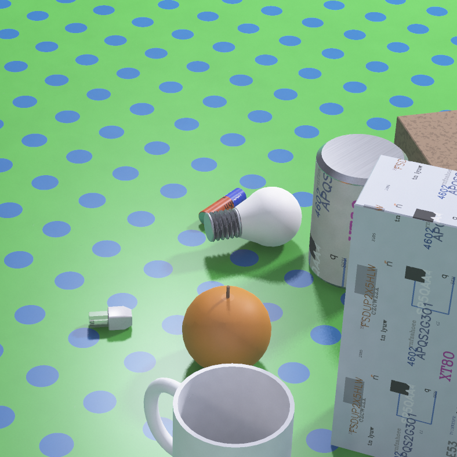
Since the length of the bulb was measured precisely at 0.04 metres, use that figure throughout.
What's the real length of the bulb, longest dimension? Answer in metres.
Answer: 0.04 metres
